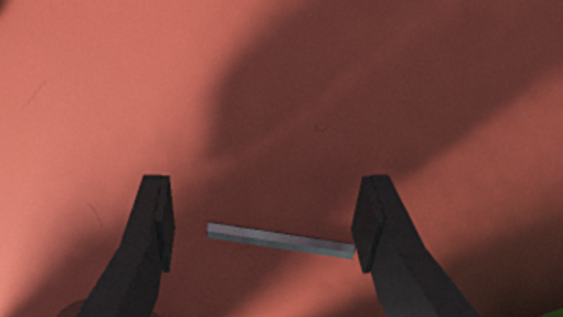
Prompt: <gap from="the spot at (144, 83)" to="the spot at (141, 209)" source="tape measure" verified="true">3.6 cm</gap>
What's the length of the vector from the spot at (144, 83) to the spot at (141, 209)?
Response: 3.6 cm

